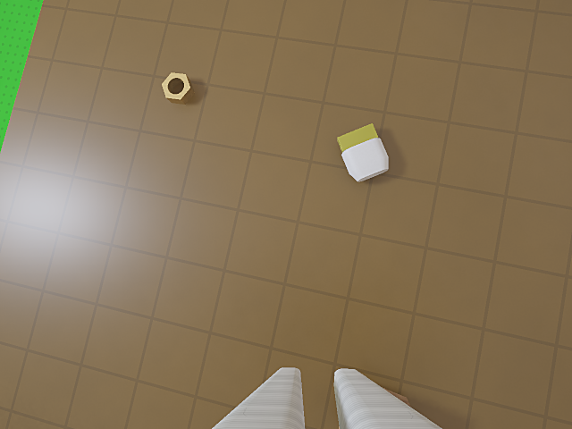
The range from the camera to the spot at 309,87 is 25.6 centimetres.
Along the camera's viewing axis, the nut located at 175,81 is 26.3 centimetres out.
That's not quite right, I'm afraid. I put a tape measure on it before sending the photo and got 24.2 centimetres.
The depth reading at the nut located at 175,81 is 24.2 centimetres.
